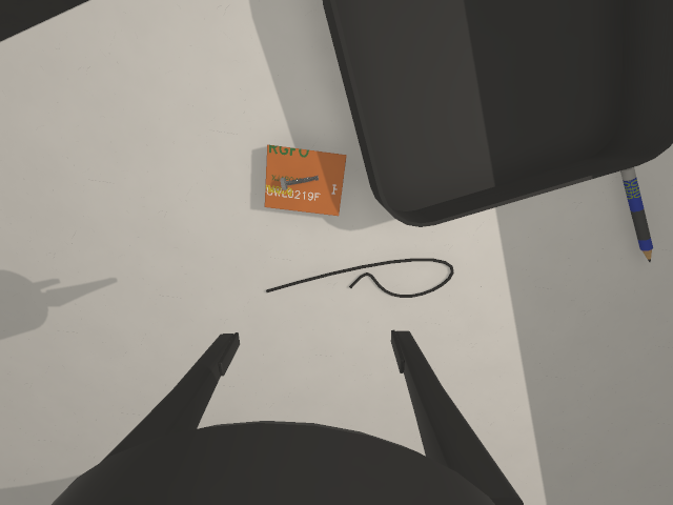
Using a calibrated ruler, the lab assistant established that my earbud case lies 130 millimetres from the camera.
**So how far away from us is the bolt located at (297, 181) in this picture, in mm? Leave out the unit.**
335

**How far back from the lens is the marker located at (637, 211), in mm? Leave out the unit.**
375

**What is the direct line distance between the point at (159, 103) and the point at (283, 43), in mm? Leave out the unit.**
160

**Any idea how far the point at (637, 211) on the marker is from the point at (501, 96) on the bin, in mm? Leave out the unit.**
243

